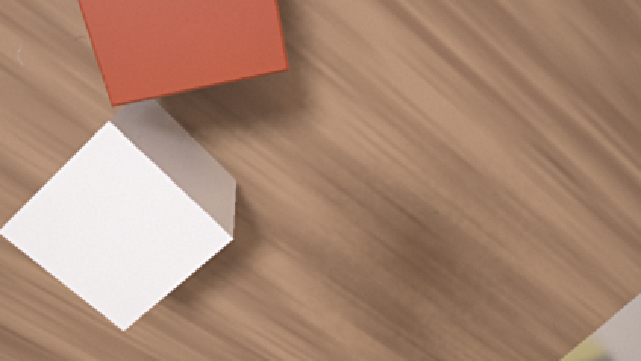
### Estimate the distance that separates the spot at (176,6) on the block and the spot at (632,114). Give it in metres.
around 0.153 meters

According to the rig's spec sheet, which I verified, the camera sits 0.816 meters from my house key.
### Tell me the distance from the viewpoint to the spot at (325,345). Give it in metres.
around 0.201 meters

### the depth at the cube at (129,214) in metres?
around 0.126 meters

